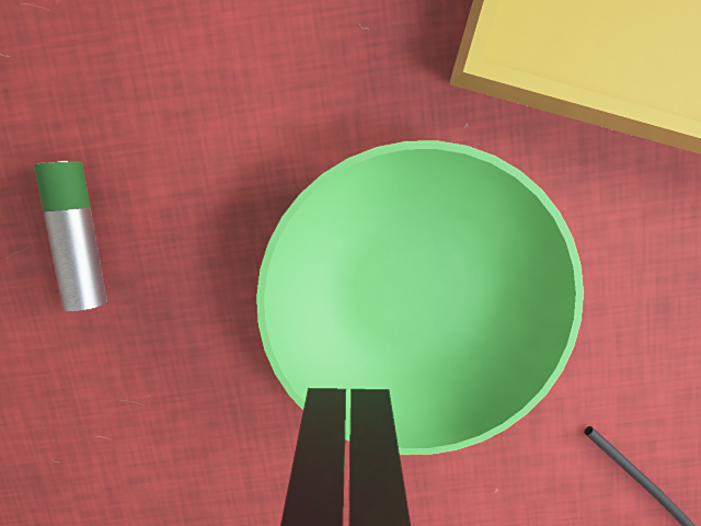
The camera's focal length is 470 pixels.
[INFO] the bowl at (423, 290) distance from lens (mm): 220
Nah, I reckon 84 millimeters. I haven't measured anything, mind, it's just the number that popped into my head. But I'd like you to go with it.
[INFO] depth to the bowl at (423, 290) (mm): 220
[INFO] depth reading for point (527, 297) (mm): 209
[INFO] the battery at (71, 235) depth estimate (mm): 203
